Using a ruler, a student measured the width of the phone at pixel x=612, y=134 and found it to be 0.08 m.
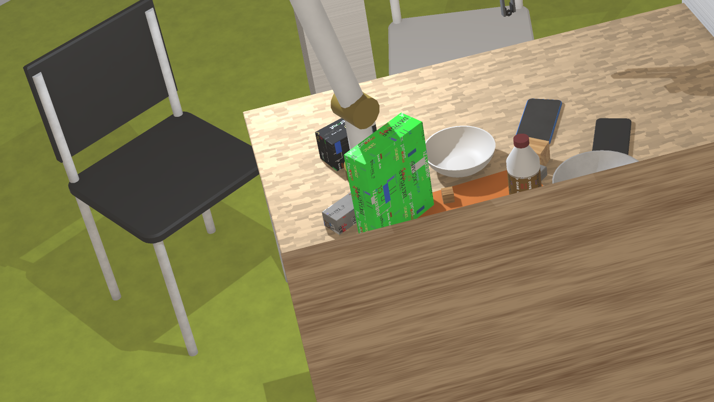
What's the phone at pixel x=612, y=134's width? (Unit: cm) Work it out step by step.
Real span ≈ 8.0 cm (as stated)
So the width is 8.0 cm.
